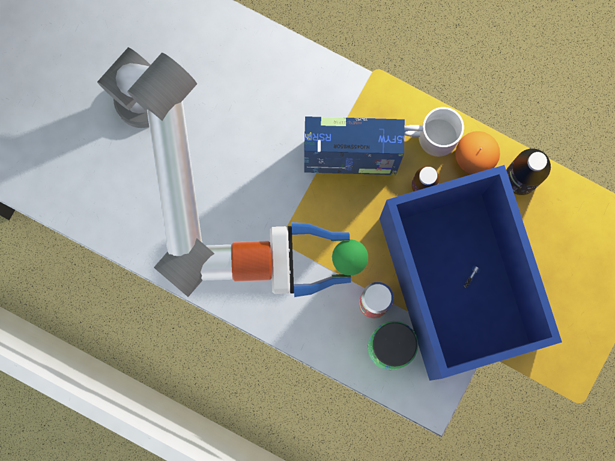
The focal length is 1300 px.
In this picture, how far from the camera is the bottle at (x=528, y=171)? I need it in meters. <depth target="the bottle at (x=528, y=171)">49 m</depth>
It looks closer to 2.18 m, so I'd double-check that 49 m.
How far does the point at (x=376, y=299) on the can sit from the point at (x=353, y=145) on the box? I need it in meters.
0.26 m
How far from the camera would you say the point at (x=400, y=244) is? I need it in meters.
2.09 m
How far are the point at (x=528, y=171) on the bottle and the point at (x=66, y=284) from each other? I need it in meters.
1.42 m
